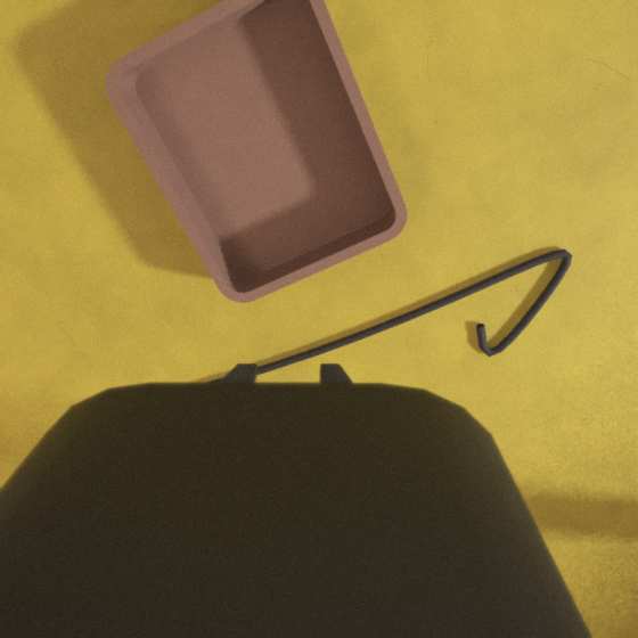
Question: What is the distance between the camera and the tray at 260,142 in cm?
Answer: 34 cm

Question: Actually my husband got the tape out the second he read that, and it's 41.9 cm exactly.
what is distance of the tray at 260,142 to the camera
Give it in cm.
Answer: 41.9 cm

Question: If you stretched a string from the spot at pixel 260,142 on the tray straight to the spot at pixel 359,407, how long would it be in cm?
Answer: 34.9 cm

